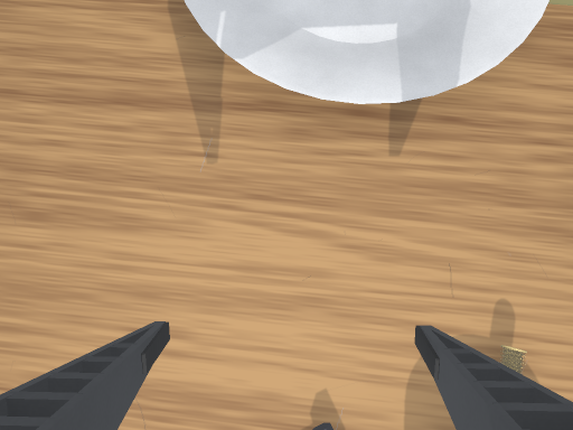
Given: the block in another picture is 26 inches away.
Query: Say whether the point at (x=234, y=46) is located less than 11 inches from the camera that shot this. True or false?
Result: true
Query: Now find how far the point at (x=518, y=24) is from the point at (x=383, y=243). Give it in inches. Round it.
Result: 5 inches
